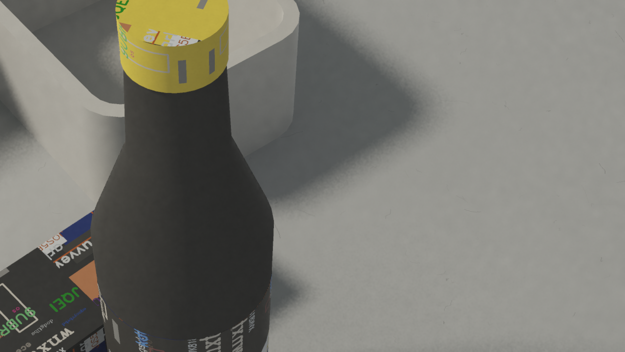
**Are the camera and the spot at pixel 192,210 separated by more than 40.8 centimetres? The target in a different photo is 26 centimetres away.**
No

